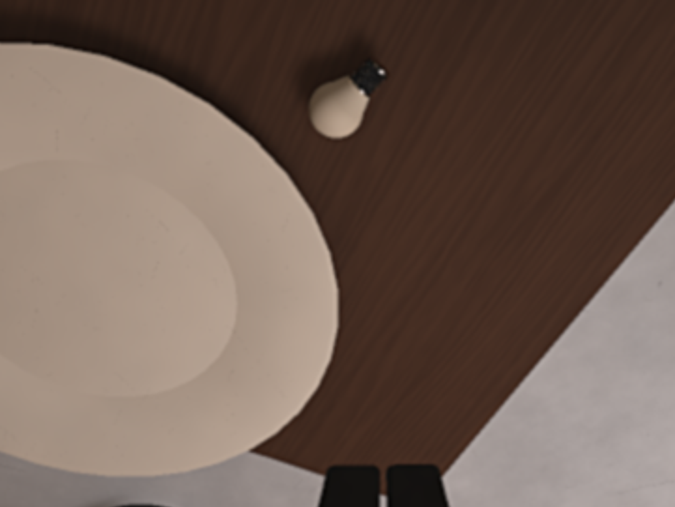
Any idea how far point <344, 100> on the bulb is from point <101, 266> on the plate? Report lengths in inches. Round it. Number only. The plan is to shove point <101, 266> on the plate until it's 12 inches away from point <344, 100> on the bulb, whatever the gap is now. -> 6
